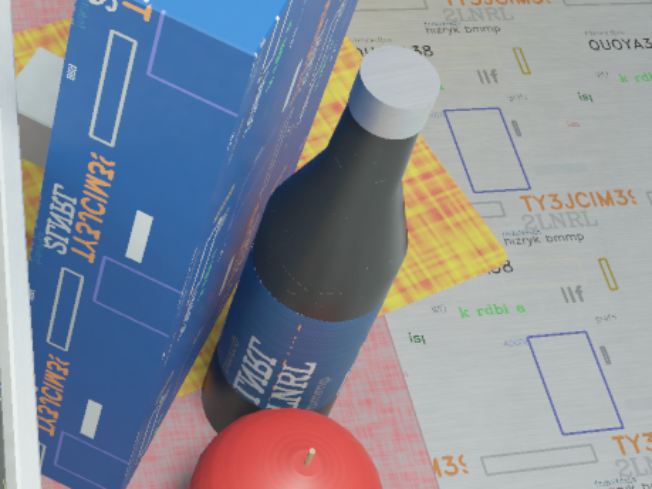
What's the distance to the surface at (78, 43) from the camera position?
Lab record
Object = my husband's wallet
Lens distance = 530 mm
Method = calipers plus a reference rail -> Maybe 530 mm.
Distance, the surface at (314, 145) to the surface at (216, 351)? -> Roughly 173 mm in a straight line.
